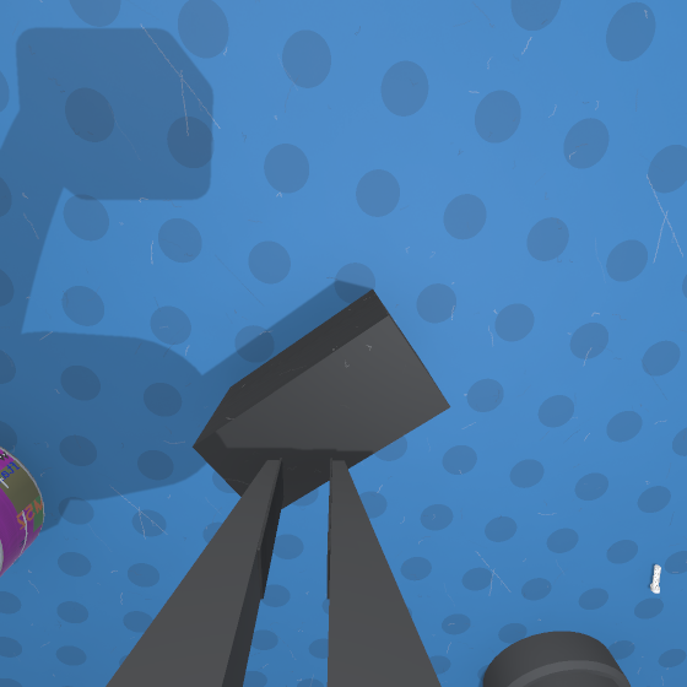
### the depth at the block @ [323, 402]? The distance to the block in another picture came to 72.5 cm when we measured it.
12.9 cm.

